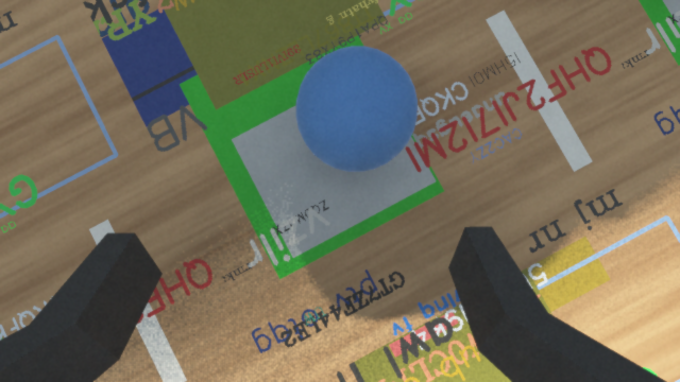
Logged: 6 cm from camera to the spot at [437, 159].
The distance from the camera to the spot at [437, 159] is 6 cm.
